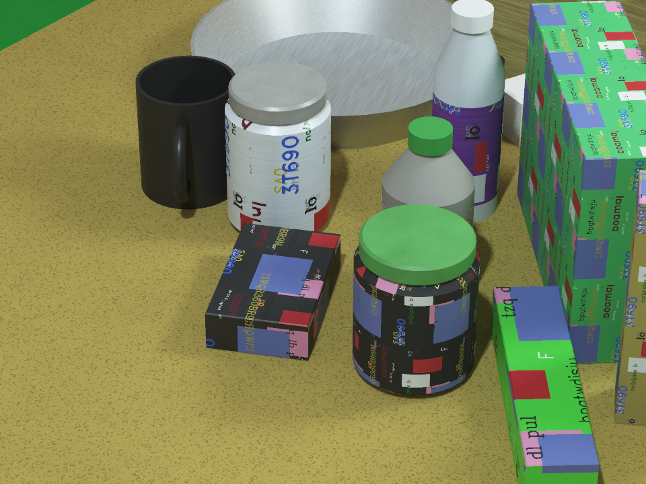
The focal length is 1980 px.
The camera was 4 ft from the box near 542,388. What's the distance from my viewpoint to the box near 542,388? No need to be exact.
That's 4 ft.
